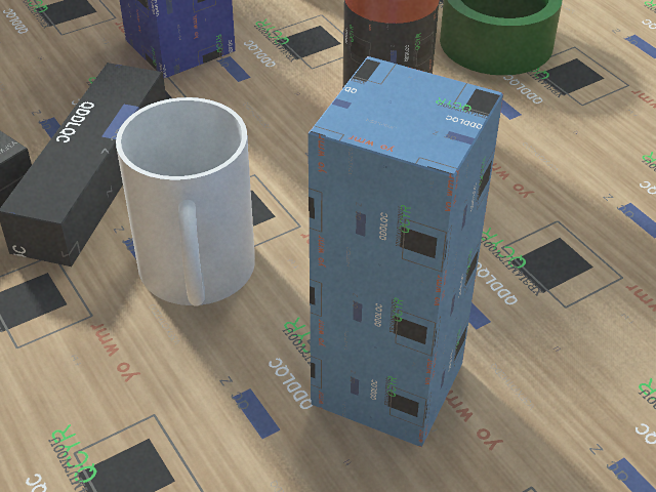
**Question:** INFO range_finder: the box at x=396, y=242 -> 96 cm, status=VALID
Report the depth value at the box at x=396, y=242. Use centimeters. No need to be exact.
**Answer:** 96 cm

